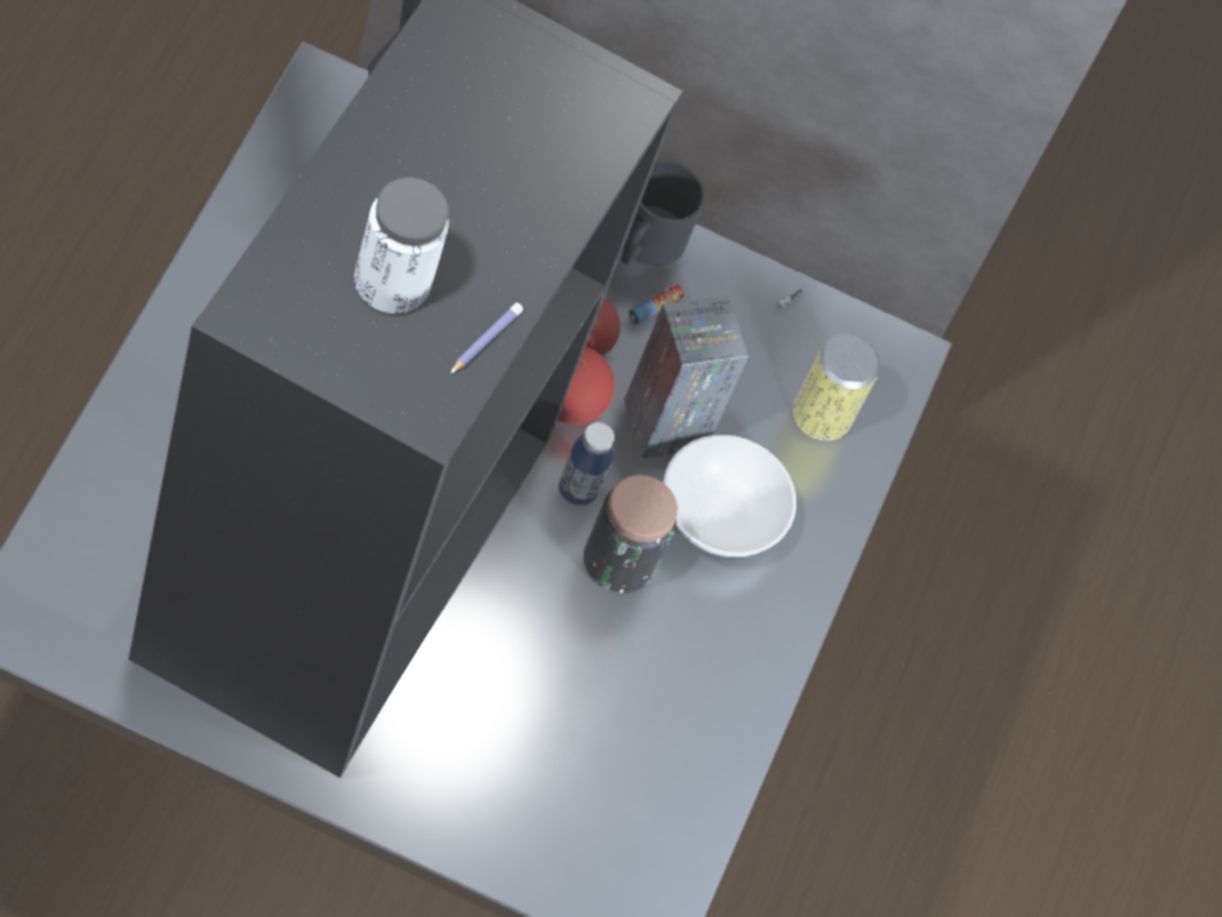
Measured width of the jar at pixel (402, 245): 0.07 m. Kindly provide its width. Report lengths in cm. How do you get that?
Actual span ≈ 7.0 cm (from the question)
No estimate is needed, so the answer is 7.0 cm.
